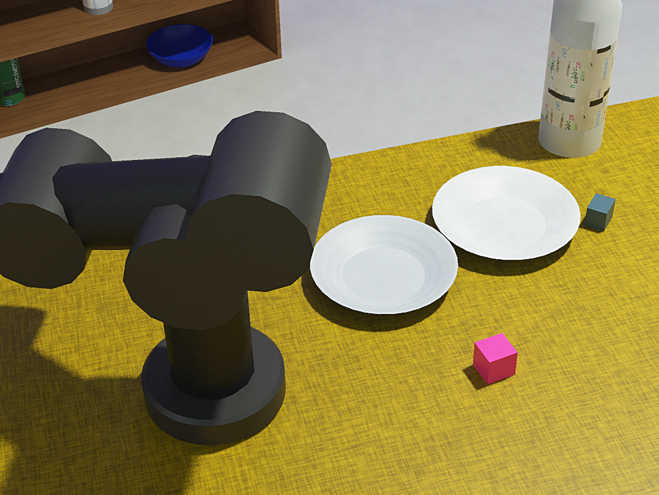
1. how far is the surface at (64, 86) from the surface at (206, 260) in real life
177.4 cm
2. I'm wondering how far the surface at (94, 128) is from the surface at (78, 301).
132.7 cm
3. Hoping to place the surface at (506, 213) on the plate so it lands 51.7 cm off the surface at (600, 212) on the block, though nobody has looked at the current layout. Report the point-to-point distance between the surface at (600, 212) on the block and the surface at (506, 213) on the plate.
10.4 cm
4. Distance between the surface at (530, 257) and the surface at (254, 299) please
29.6 cm
